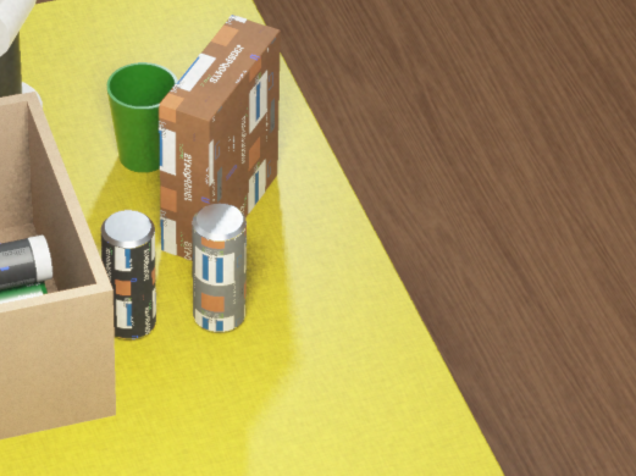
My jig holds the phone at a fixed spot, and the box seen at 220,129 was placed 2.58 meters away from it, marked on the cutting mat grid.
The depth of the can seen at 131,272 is 2.54 meters.
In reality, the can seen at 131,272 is 0.04 meters wide.
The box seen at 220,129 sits 2.58 meters from the camera.
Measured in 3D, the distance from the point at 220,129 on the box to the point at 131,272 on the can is 0.14 meters.
